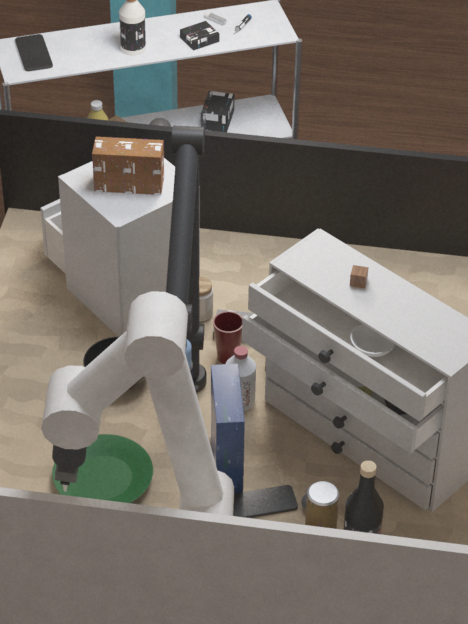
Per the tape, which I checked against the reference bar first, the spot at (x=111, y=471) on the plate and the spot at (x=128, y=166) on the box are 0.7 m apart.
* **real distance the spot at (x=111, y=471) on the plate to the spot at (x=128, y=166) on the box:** 0.7 m.
